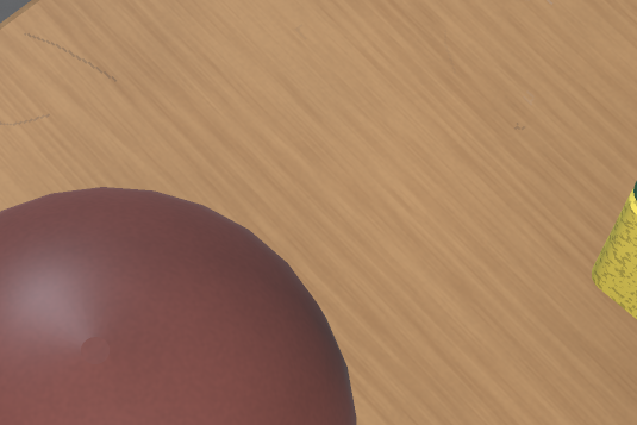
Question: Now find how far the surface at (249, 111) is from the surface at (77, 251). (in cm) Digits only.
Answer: 8.5

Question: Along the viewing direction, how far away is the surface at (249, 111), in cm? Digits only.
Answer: 31.1

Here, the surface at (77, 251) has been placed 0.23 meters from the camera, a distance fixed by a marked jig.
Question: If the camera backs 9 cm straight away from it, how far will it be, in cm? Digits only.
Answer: 32

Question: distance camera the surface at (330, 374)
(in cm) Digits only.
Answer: 24.1

